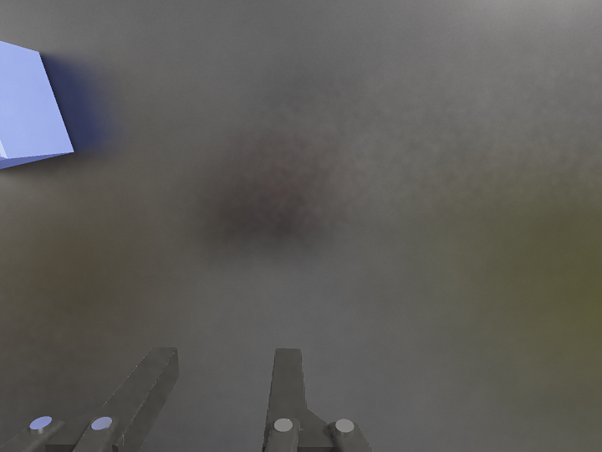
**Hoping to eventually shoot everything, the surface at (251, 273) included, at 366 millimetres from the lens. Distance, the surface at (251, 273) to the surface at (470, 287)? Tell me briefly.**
From the surface at (251, 273) to the surface at (470, 287) it is 115 millimetres.

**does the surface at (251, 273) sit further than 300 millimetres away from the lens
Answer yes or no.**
No.

